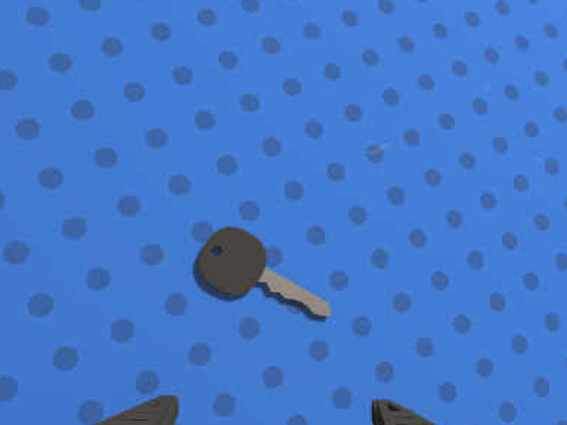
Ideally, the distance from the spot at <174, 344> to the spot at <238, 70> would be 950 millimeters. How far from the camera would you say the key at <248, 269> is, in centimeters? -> 19.6 centimetres.
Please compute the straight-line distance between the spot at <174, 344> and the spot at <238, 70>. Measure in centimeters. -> 11.2 centimetres
